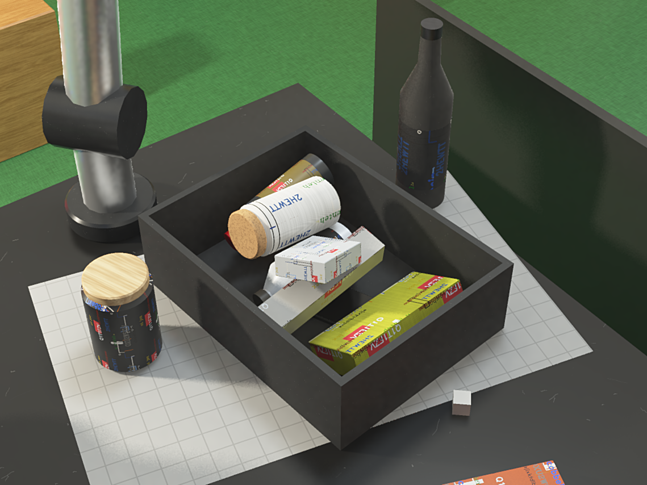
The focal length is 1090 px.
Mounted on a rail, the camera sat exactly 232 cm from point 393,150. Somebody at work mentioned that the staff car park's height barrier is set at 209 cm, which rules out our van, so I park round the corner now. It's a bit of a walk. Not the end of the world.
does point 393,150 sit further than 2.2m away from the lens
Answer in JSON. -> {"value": true}
